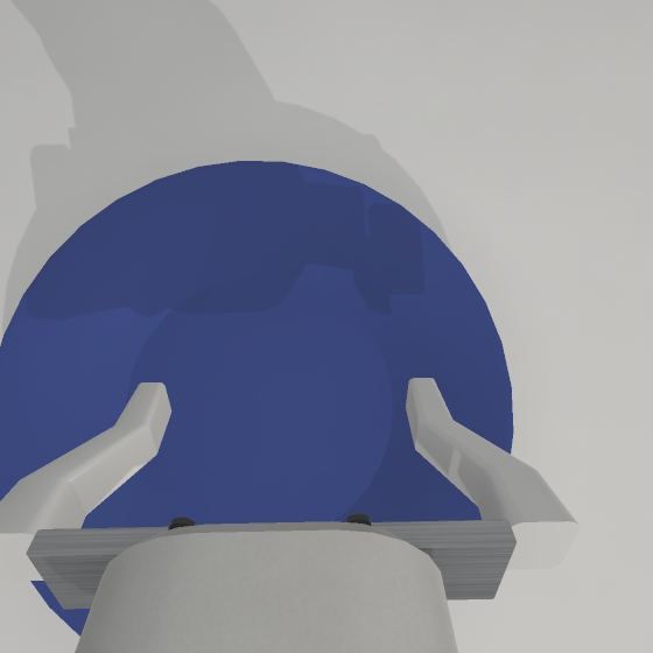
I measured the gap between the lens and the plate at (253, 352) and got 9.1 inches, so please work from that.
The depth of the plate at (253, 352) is 9.1 inches.
